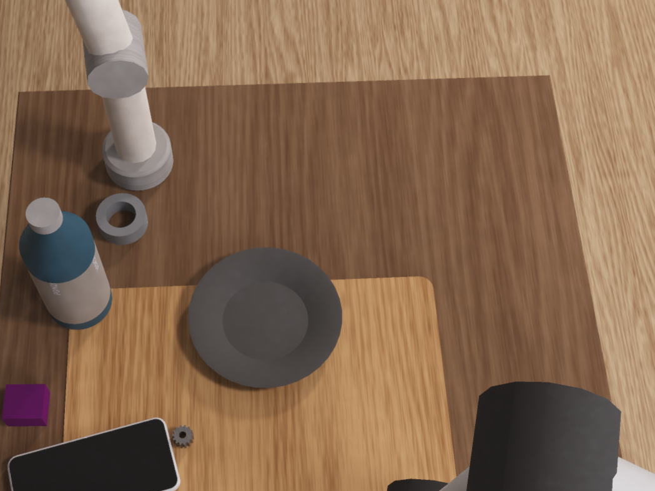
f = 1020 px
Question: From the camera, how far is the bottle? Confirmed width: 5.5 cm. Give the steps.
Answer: Actual size = 5.5 cm, as given
Edges: (32, 278), (96, 247)
Size in pixels = sqrt((96 - 32)**2 + (278 - 247)**2) = 71 px
Depth = focal length * actual size / size in pixels = 1020 * 5.5 / 71 = 79.0 cm
